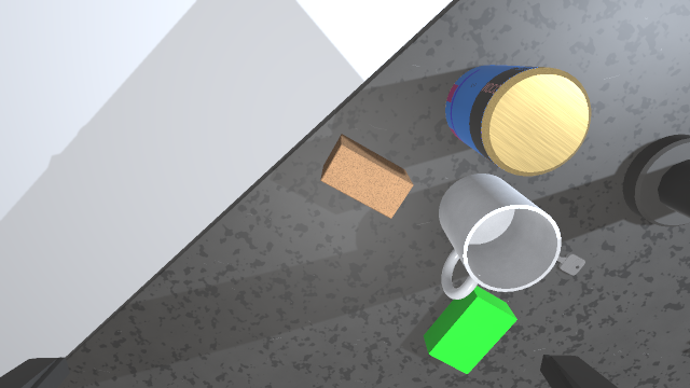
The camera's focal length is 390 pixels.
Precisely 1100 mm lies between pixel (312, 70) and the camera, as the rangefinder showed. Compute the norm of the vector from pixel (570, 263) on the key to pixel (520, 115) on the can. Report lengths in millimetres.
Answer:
228 mm
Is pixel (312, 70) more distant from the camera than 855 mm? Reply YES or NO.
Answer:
YES
